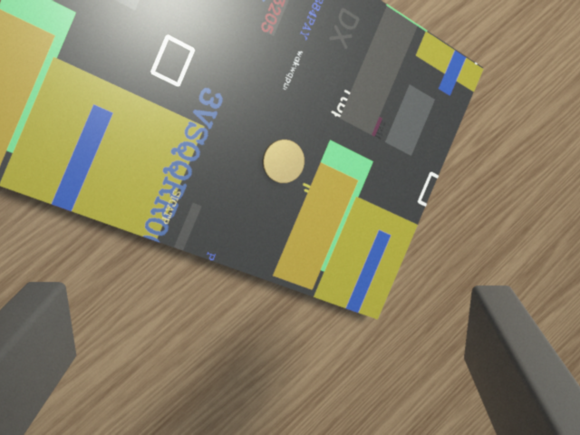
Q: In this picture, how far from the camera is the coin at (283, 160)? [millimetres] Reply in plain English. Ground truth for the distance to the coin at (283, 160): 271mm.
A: Along the camera's viewing axis, the coin at (283, 160) is 271mm out.
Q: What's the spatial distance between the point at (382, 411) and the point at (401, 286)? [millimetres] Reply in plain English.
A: The point at (382, 411) and the point at (401, 286) are 75mm apart.
